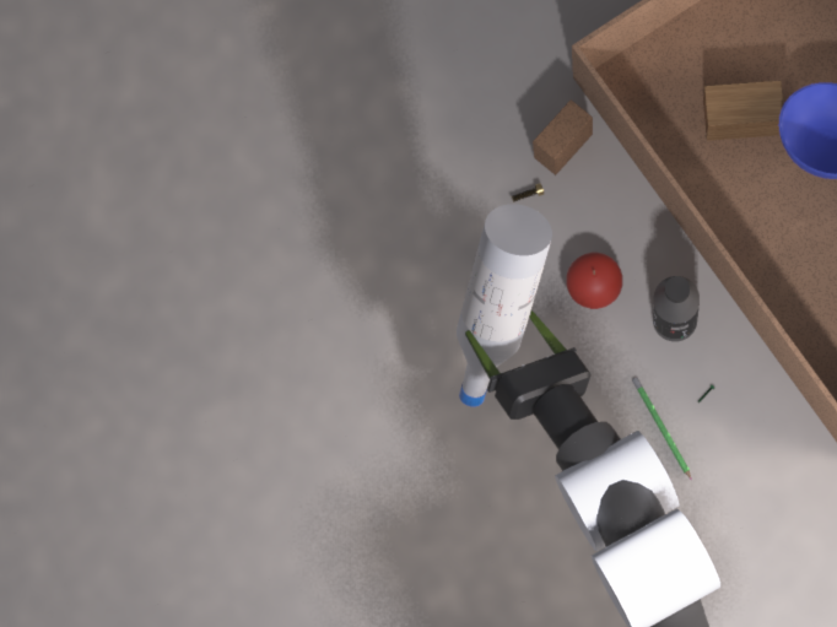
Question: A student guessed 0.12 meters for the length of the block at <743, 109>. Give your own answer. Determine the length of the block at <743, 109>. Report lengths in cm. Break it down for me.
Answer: Distance from the camera ≈ 364.6 cm
Endpoints: (705, 113), (782, 107)
Size in the image = √((782 - 705)² + (113 - 107)²) = 77 px
Focal length ≈ 2930 px
Real size = distance from the camera · size in the image / focal length = 364.6 · 77 / 2930 = 9.6 cm
